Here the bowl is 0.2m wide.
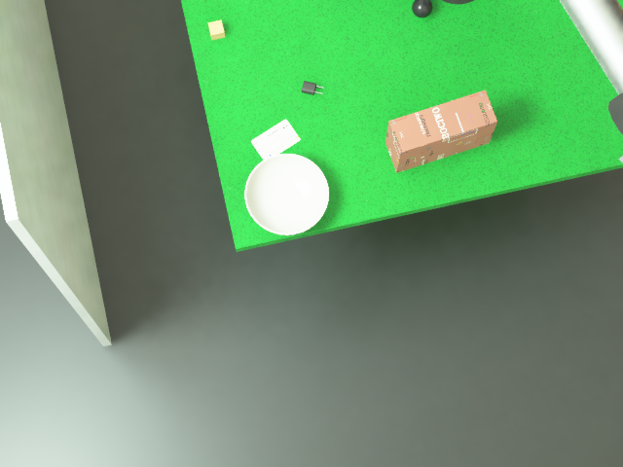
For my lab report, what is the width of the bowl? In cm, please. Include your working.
Actual span = 20.0 cm (as stated)
So the width is 20.0 cm.
